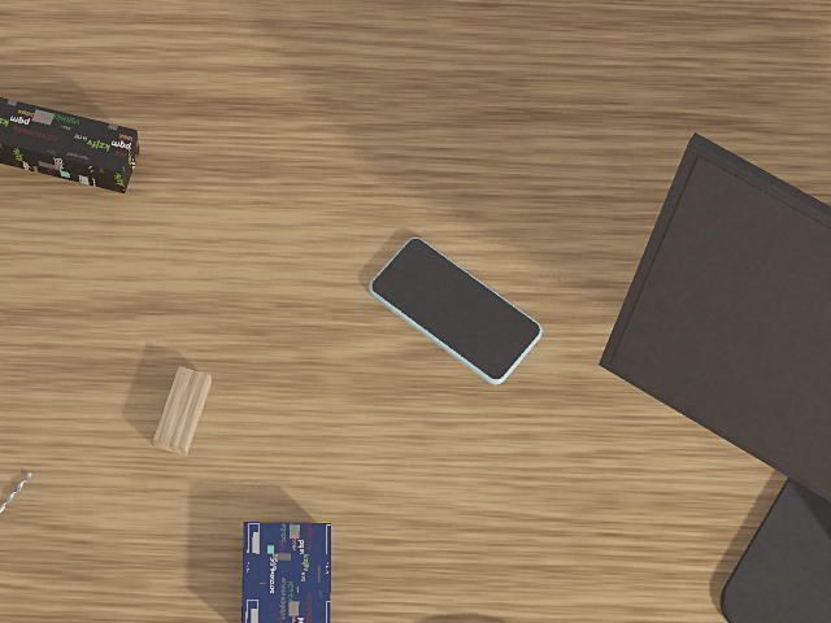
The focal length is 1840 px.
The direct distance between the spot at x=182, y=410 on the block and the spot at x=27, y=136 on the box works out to 0.3m.
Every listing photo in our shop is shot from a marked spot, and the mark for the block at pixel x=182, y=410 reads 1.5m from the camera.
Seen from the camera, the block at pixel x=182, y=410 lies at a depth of 1.5m.
